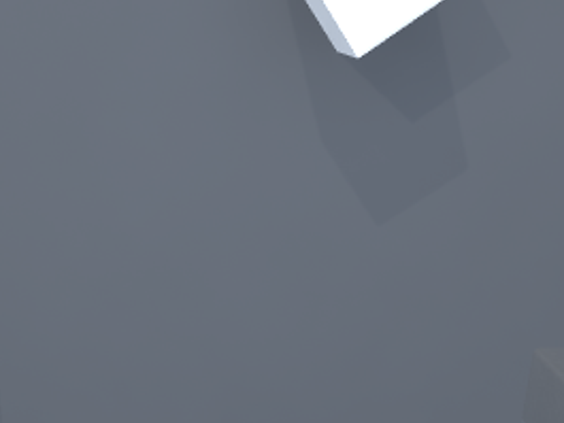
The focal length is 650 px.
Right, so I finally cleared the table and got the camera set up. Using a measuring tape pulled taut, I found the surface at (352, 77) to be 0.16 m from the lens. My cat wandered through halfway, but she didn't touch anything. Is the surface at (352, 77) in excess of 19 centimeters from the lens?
no
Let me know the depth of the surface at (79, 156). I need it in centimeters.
15.9
